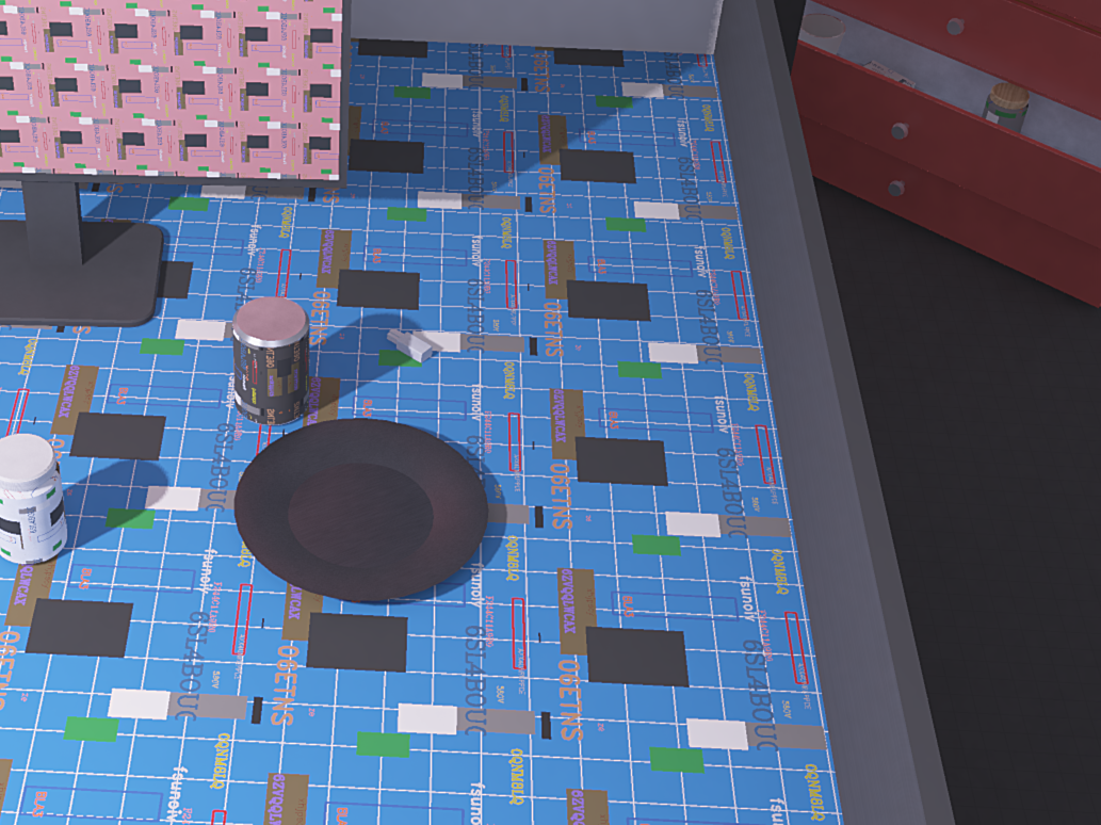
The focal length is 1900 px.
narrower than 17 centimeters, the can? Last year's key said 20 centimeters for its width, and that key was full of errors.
Yes.
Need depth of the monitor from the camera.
188 centimeters.
